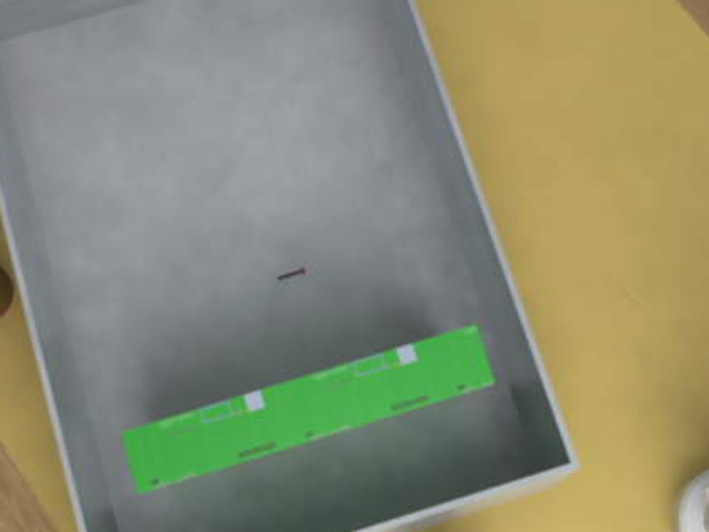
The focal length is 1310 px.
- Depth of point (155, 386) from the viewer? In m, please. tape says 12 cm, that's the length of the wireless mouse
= 1.247
